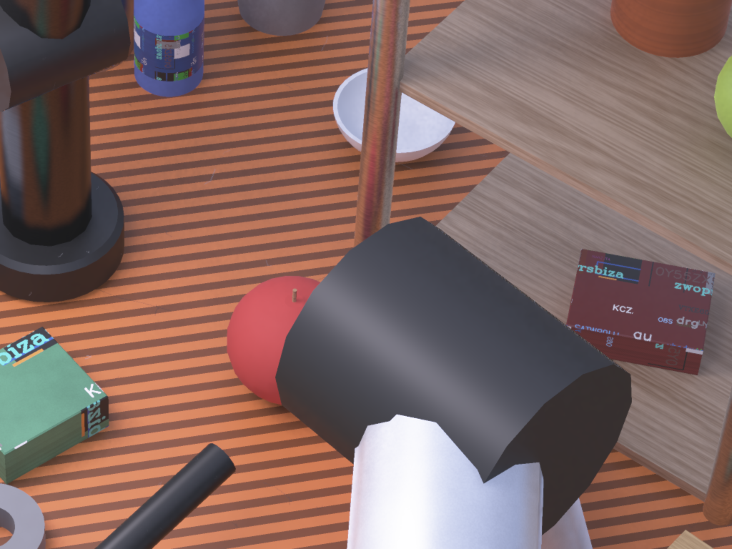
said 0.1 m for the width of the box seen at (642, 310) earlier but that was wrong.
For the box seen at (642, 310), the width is 0.09 m.
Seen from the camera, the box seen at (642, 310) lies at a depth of 1.84 m.
